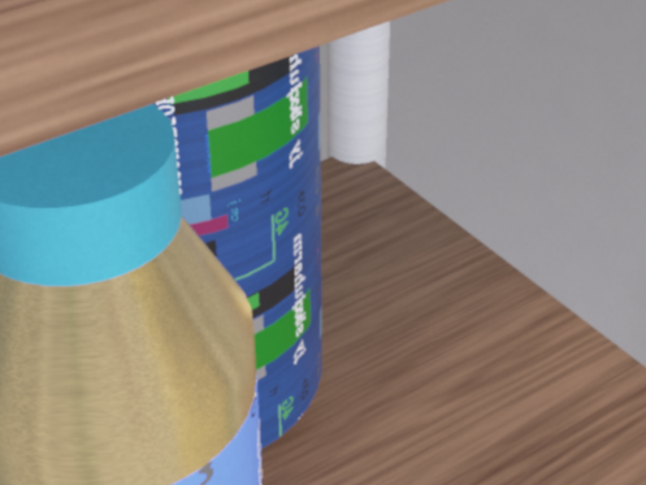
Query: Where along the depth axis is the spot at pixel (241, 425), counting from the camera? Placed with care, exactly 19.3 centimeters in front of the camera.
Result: 19.3 centimeters
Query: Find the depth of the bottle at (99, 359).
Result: 17.2 centimeters
